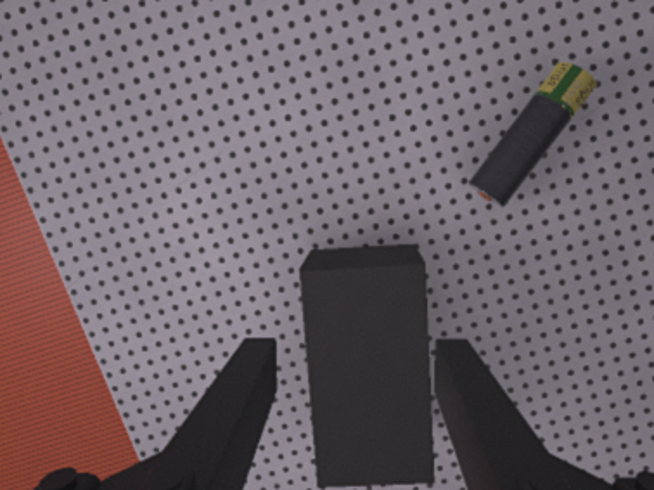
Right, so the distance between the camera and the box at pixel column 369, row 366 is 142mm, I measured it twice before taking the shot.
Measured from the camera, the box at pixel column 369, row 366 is 142mm away.
